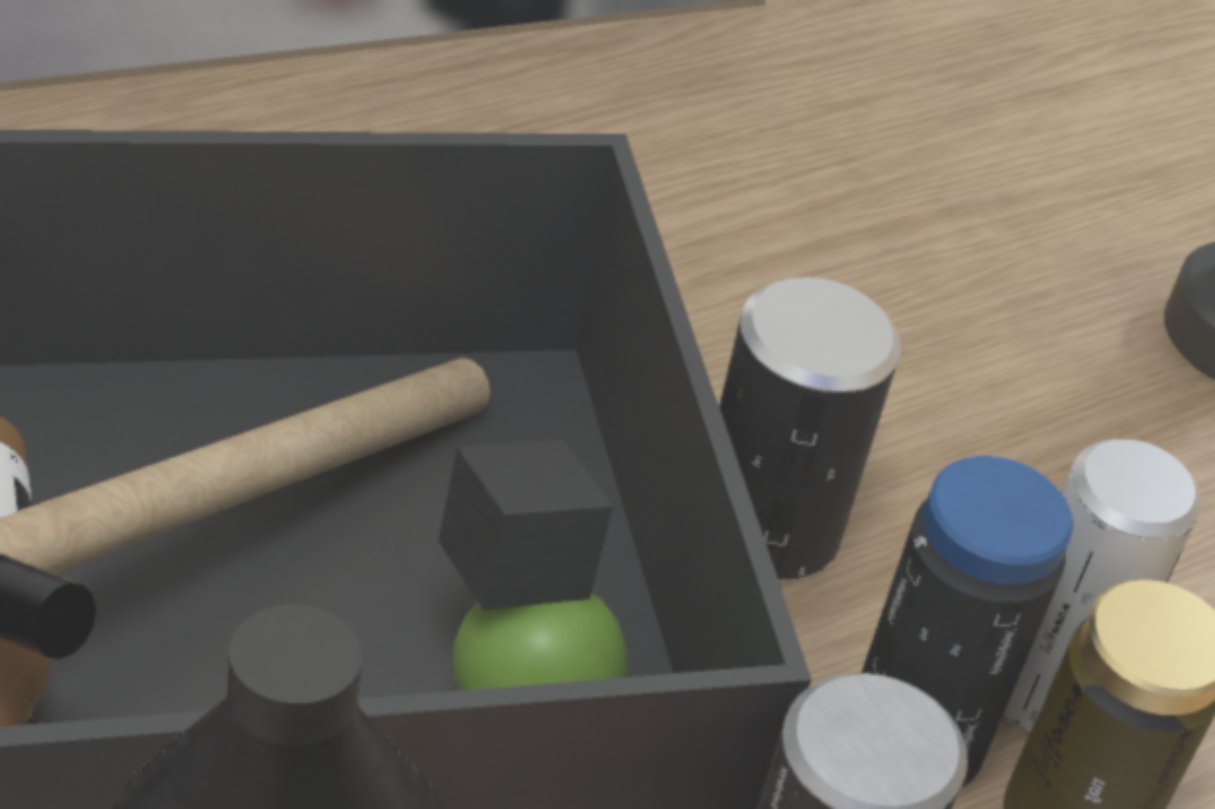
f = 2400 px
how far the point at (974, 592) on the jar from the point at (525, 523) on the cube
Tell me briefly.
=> ~16.6 cm
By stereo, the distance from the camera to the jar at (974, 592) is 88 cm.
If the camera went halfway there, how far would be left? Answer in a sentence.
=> That would be 44 cm.
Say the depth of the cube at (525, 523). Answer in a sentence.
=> That's 86.8 cm.
